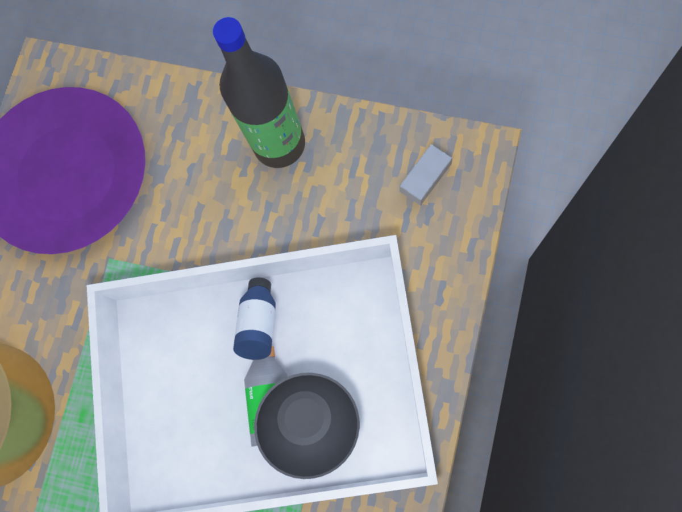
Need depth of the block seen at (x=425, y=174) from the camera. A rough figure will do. I'd say 97 centimetres.
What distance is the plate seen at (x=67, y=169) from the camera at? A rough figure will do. I'd say 104 centimetres.
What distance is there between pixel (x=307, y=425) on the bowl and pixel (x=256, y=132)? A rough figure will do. ~37 centimetres
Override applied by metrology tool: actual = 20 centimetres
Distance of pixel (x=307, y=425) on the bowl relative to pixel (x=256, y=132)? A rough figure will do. Using the given value, 20 centimetres.
